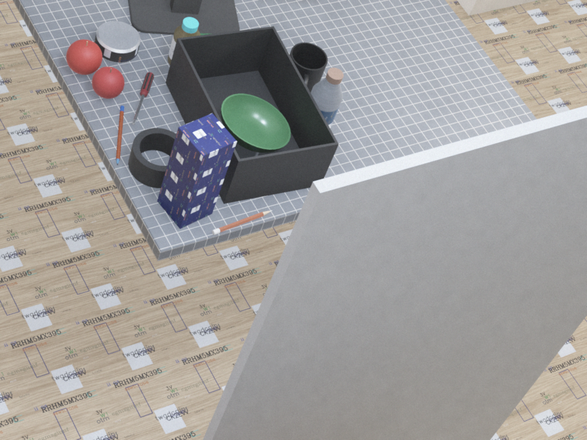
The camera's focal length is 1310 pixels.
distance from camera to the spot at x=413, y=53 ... 273 cm
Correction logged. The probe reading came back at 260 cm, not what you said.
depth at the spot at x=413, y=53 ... 260 cm
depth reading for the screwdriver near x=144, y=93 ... 233 cm
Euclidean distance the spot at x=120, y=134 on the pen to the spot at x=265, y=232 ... 109 cm
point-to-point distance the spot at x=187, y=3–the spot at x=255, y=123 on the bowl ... 29 cm
